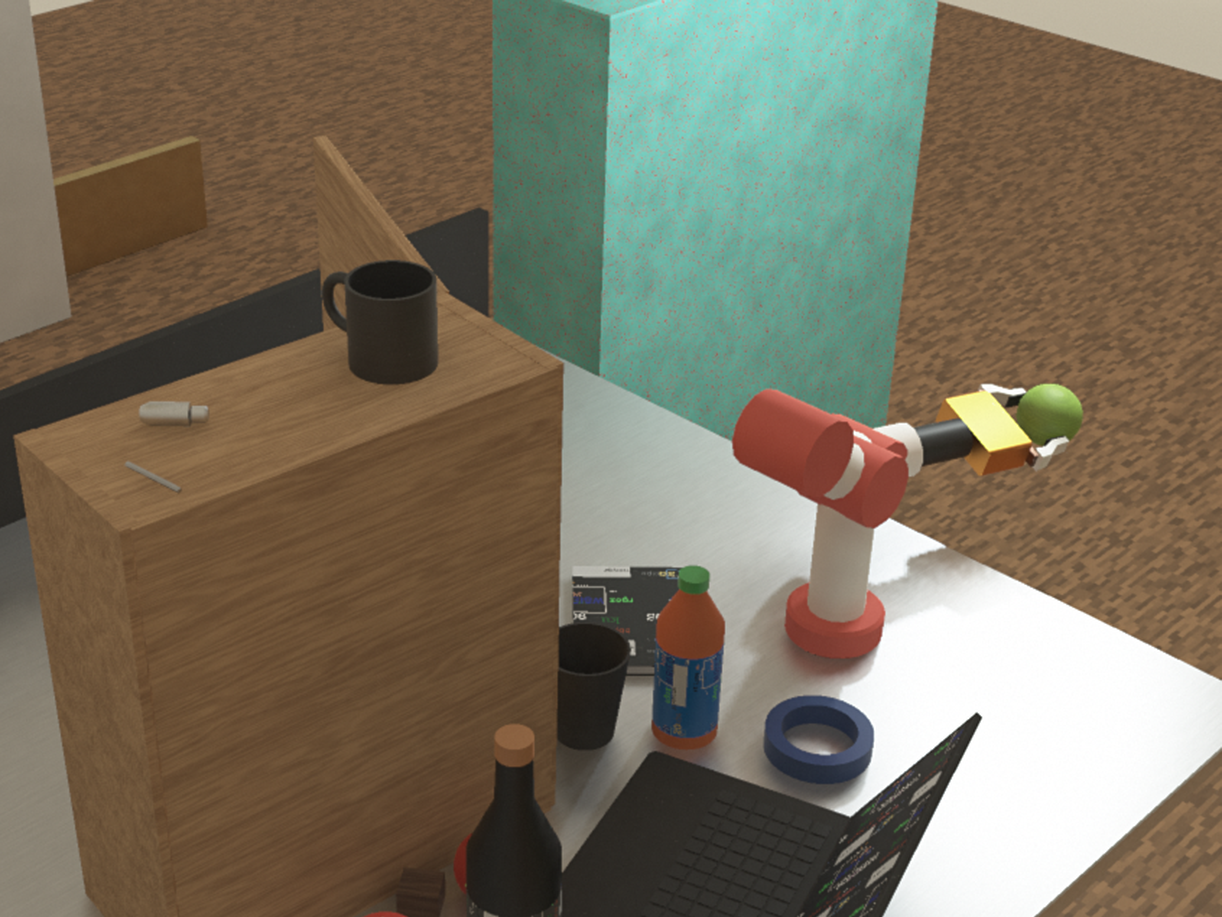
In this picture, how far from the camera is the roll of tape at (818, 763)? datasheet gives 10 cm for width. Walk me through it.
Actual size ≈ 10.0 cm (from the question)
Opposite edges: (765, 733), (872, 746)
Size in the image = sqrt((872 - 765)^2 + (746 - 733)^2) = 108 px
Focal length ≈ 1890 px
Distance from the camera = focal length * actual size / size in the image = 1890 * 10.0 / 108 = 175.0 cm
